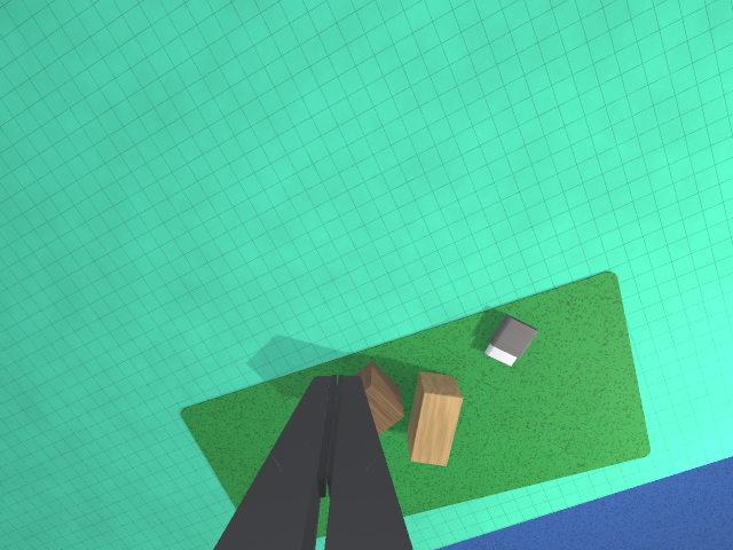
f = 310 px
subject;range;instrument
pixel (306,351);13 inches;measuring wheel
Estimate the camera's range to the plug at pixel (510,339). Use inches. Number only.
12
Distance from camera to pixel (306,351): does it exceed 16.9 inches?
no
